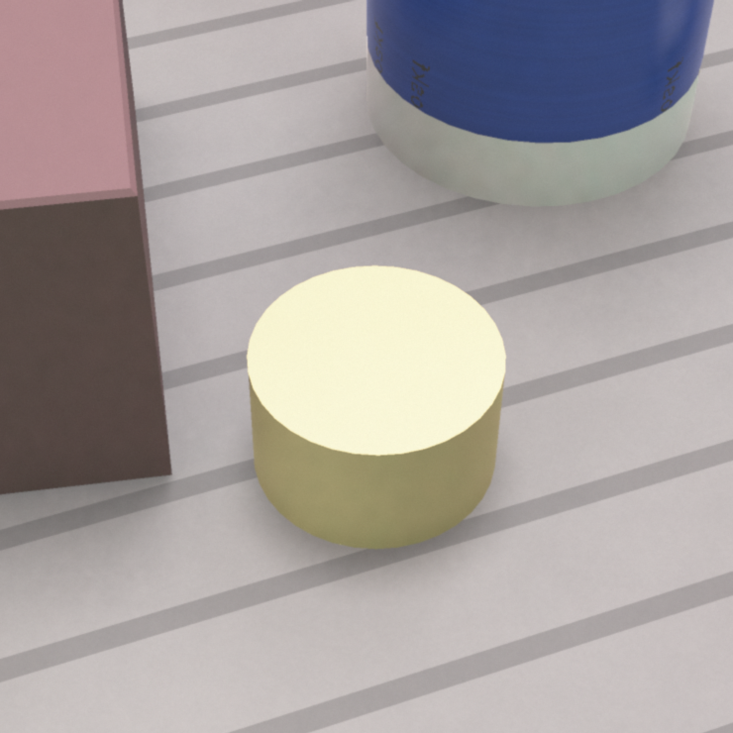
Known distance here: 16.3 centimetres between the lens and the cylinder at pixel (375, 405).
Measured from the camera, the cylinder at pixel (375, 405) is 16.3 centimetres away.
